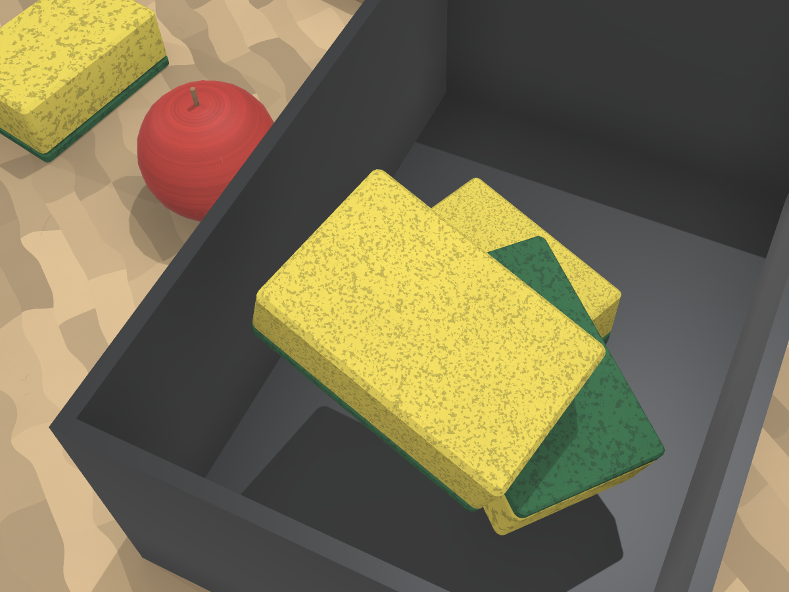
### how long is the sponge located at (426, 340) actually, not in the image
~10.3 cm.

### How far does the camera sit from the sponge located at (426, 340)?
~32.8 cm.

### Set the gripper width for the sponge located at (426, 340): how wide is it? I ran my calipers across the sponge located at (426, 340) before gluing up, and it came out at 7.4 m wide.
7.4 m can't be right. It looks like about 7.4 cm.

